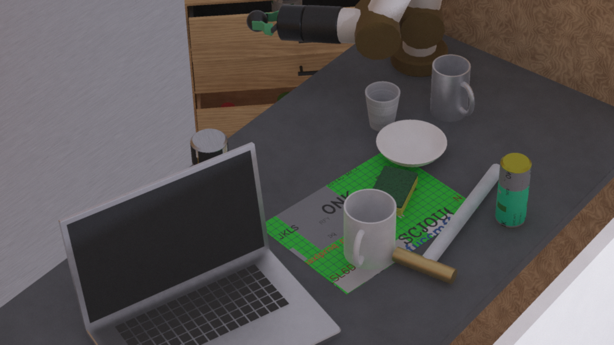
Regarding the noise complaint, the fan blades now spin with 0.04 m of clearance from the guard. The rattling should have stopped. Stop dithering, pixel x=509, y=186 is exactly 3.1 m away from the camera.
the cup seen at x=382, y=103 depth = 3.39 m
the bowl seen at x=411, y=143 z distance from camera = 3.42 m
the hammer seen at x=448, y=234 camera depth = 3.12 m
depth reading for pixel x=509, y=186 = 3.1 m
